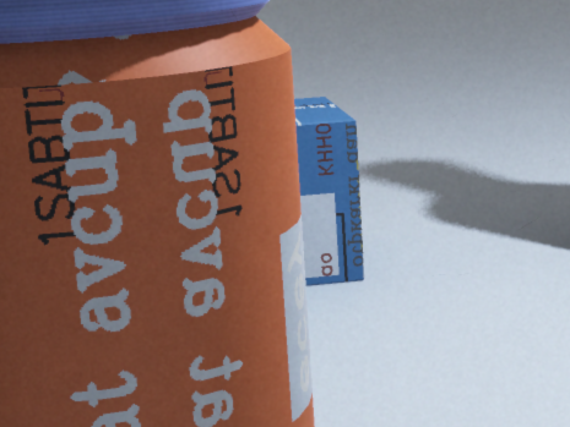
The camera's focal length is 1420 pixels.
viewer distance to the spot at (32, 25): 174 mm
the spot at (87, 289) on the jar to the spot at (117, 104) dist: 23 mm
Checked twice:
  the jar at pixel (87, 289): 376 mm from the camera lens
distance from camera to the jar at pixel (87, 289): 376 mm
